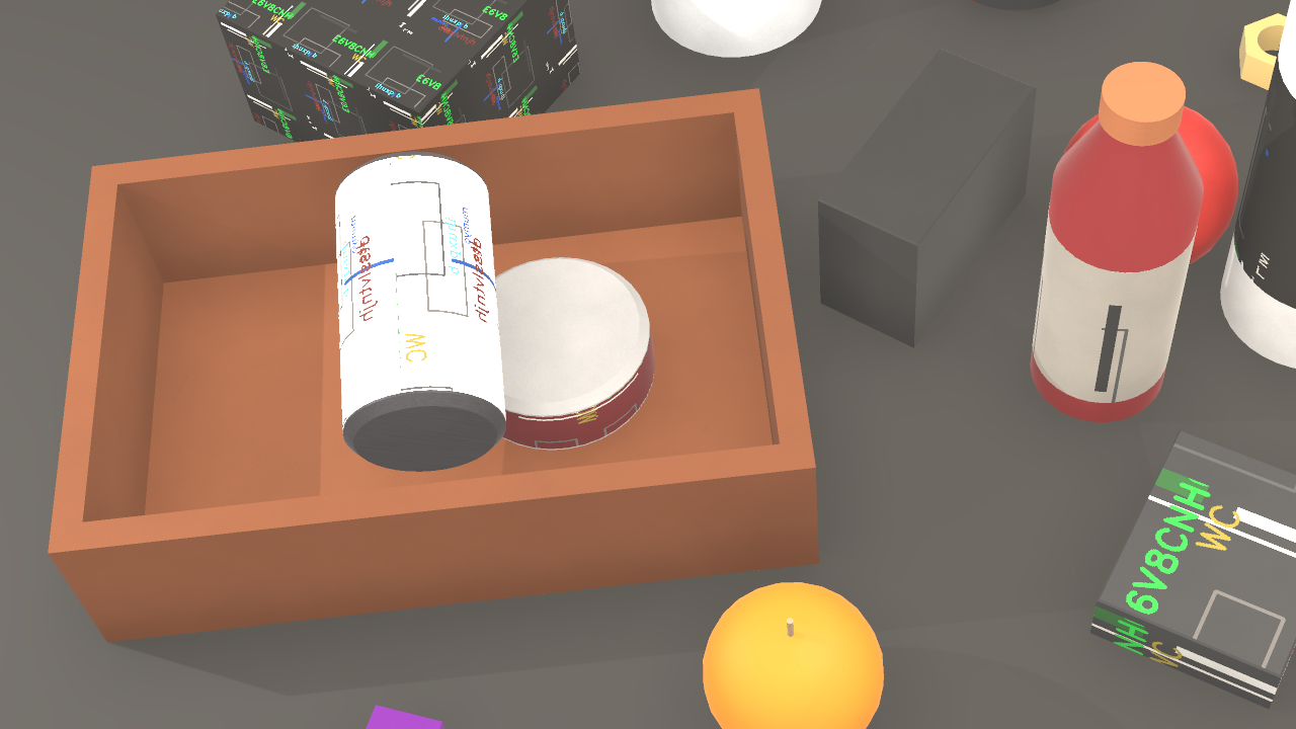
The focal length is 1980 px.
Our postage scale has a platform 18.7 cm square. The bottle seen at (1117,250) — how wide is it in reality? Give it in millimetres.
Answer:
56
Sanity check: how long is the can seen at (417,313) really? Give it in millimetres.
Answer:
134
